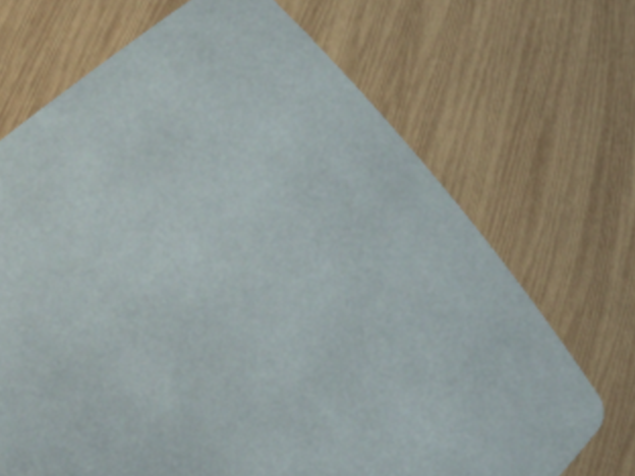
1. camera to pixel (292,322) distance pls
36.7 centimetres
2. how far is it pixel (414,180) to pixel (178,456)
18.7 centimetres
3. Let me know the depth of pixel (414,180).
40.2 centimetres
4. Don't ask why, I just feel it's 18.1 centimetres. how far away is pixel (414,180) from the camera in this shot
40.2 centimetres
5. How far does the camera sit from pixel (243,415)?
35.1 centimetres
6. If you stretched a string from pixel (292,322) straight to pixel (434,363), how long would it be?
7.9 centimetres
